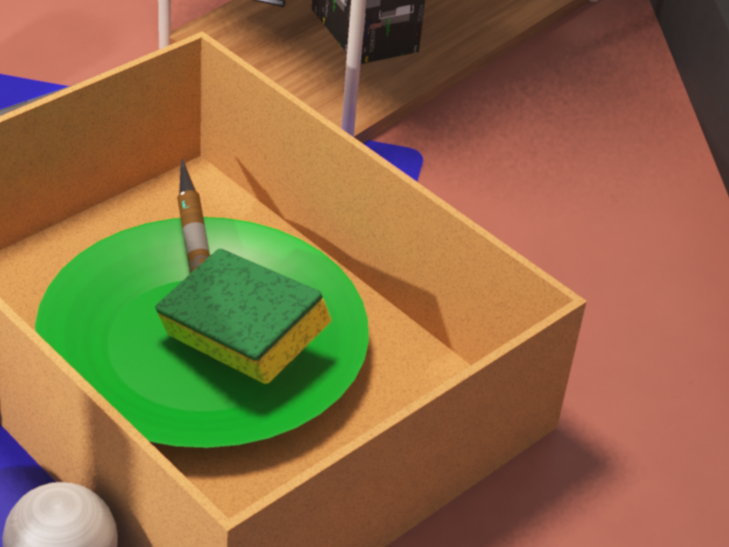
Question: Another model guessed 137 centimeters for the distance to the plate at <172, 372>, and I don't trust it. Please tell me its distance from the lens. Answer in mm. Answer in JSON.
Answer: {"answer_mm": 1079}

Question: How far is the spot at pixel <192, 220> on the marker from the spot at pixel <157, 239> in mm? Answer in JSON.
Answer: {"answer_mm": 34}

